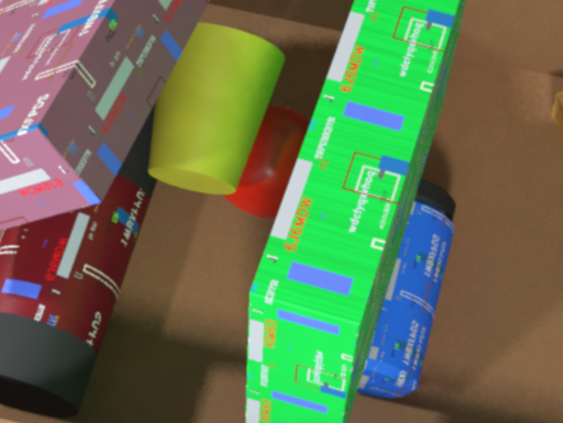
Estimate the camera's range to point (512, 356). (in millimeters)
approximately 1024 millimeters
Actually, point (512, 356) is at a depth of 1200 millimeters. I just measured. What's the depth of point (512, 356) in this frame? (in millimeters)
1200 millimeters
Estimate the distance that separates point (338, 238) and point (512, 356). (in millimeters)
approximately 362 millimeters
